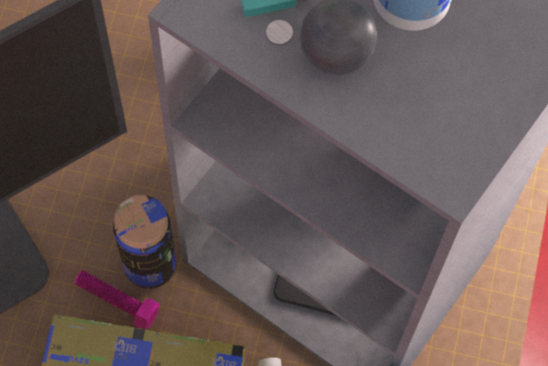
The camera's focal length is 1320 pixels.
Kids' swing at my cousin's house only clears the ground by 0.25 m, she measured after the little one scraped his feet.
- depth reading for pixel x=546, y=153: 1.602 m
